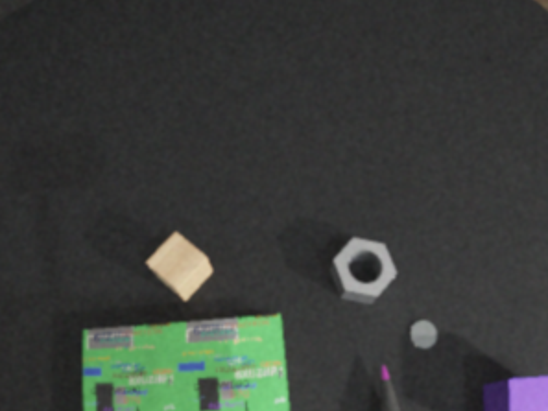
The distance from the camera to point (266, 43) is 421 mm.
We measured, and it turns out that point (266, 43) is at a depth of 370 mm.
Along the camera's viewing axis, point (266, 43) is 370 mm out.
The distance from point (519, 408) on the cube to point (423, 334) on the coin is 76 mm.
